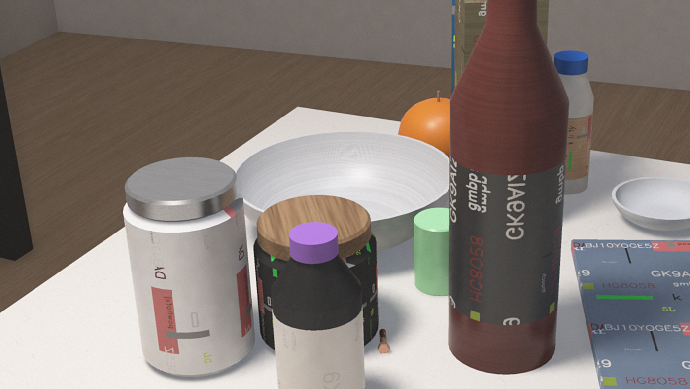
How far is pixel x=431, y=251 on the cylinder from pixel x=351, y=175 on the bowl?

About 7.7 inches.

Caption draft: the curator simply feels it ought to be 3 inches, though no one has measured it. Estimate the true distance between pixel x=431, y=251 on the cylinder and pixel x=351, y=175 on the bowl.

About 7.7 inches.

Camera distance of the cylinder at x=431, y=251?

About 32.4 inches.

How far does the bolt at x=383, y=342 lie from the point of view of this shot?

About 30.3 inches.

